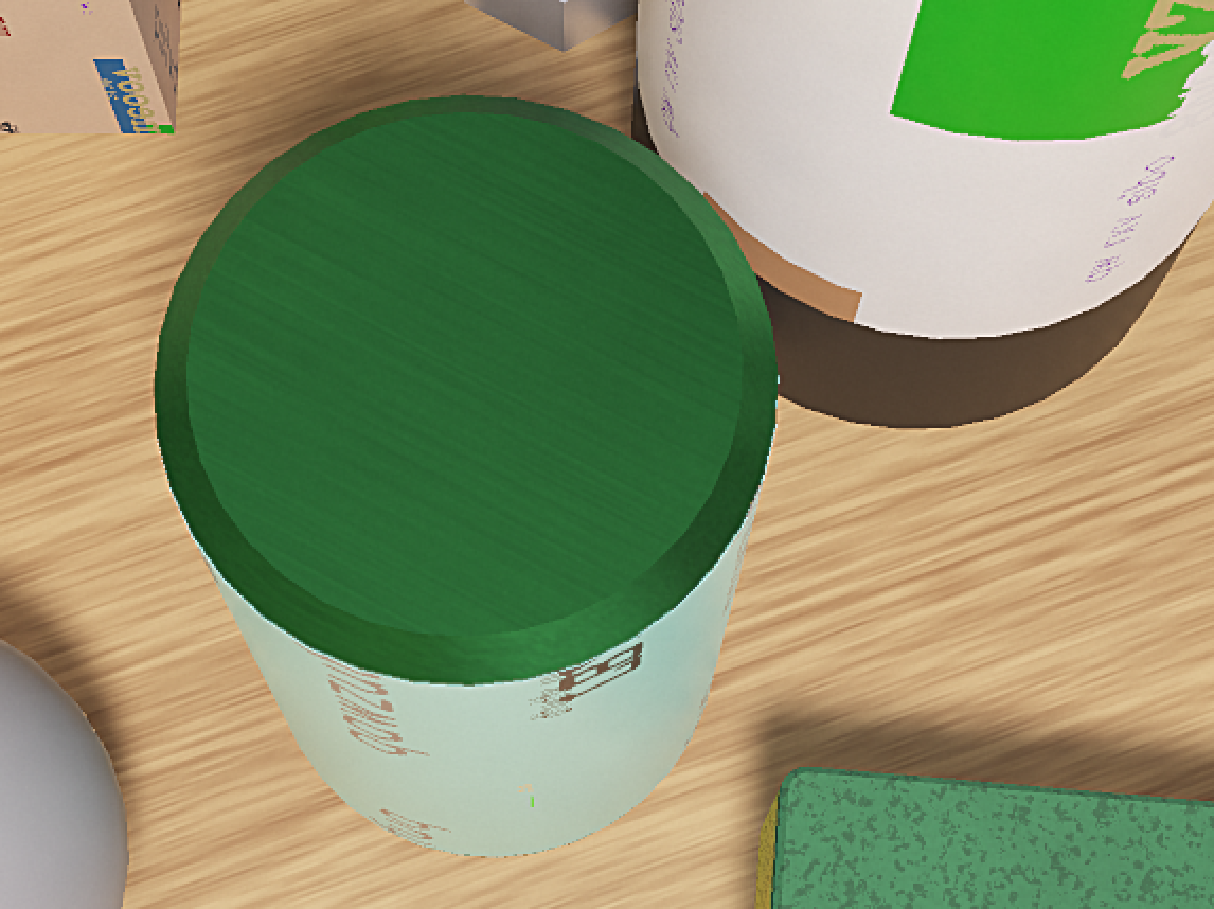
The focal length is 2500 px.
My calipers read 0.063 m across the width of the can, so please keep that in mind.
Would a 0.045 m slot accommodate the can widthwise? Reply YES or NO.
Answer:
NO
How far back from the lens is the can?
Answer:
0.252 m
